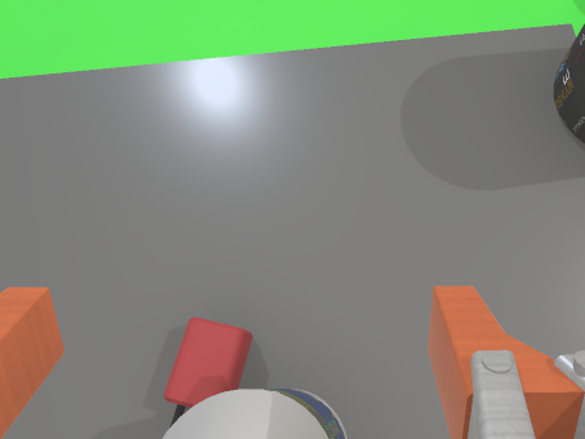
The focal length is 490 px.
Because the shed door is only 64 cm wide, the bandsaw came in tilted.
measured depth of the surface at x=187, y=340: 20.7 cm
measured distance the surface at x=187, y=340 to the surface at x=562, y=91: 20.6 cm
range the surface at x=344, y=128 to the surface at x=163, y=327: 12.8 cm
